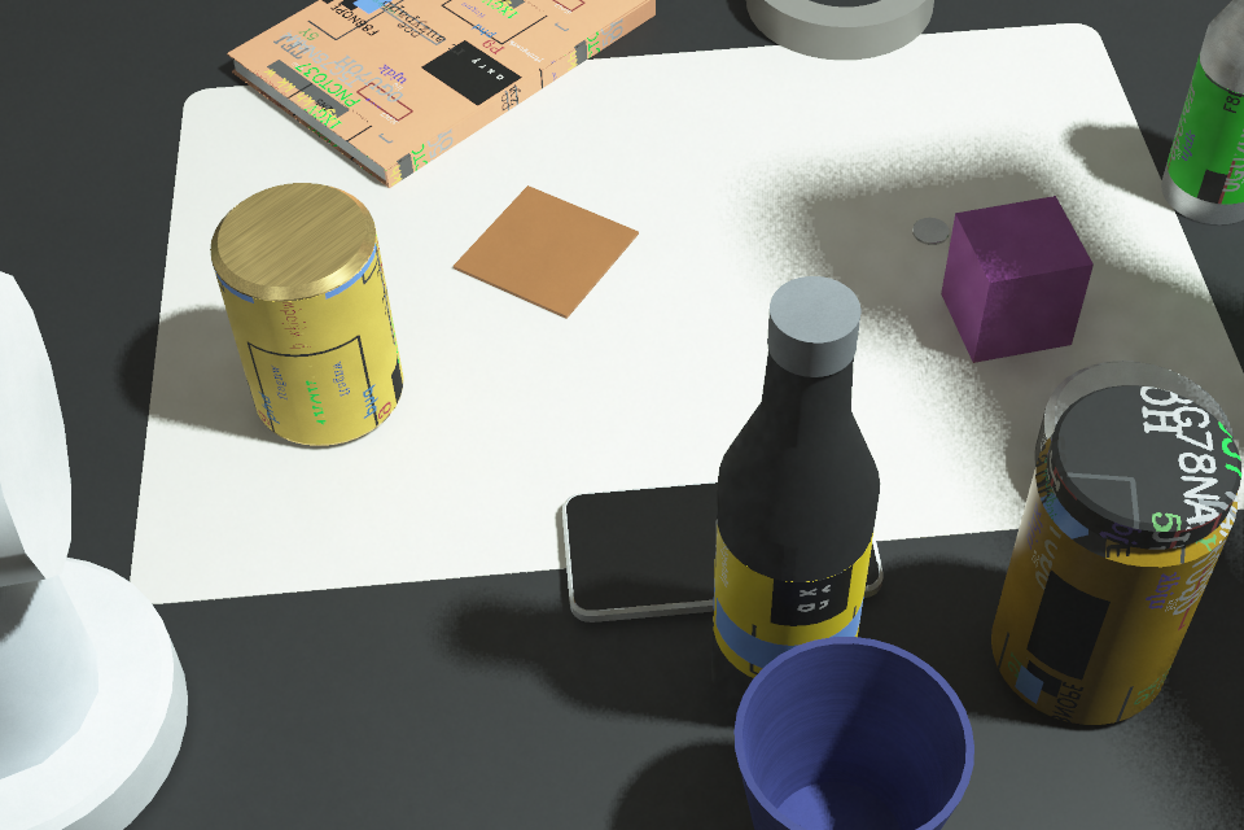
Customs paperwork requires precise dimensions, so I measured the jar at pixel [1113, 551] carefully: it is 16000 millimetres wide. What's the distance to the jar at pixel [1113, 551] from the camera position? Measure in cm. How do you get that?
16000 millimetres can't be right, so I'll go by the picture.
Physical size ≈ 7.3 cm
Opposite edges: (1022, 515), (1202, 593)
Size in pixels = sqrt((1202 - 1022)^2 + (593 - 515)^2) = 196 px
Focal length ≈ 1700 px
Distance from the camera = focal length * physical size / size in pixels = 1700 * 7.3 / 196 = 63.3 cm
